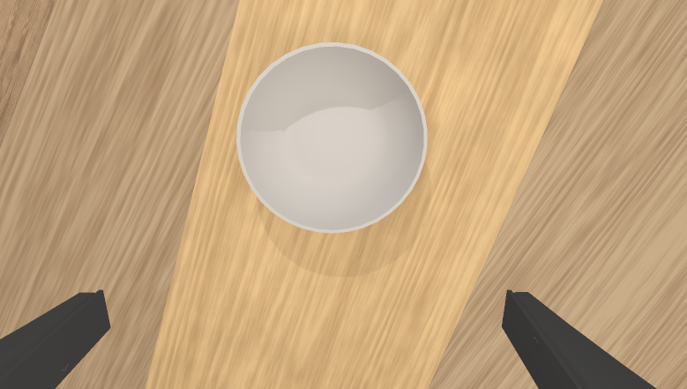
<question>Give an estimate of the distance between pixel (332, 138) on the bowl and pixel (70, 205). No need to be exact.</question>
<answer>about 24 cm</answer>
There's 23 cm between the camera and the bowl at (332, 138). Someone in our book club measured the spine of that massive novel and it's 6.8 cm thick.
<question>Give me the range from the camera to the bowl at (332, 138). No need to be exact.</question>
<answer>23 cm</answer>
